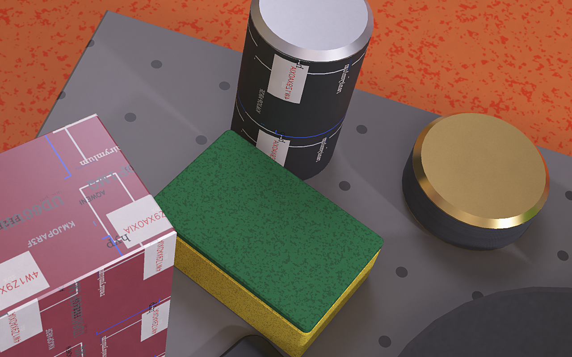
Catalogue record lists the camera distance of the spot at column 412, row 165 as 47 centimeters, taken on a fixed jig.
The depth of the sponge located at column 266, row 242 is 42 centimeters.
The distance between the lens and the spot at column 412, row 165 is 47 centimeters.
